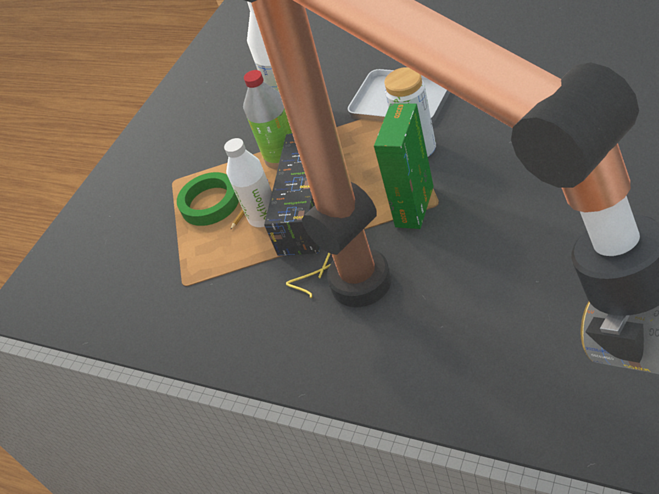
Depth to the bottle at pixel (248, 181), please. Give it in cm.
126.8

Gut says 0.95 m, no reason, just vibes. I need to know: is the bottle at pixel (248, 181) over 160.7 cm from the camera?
No

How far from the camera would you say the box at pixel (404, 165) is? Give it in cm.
115.7

